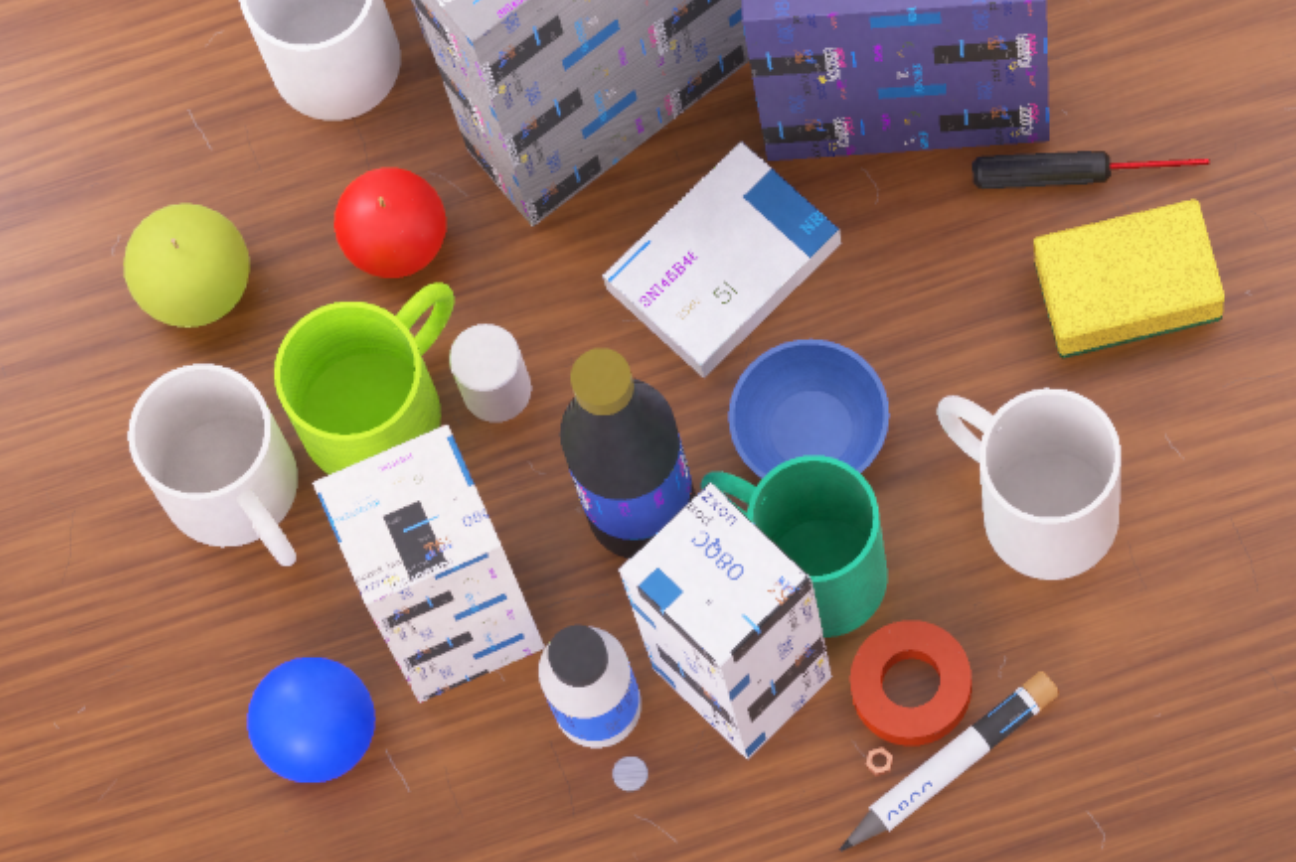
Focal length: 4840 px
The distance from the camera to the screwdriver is 2.67 m.
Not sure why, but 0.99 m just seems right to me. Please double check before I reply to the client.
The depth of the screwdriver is 2.67 m.
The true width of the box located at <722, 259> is 0.11 m.
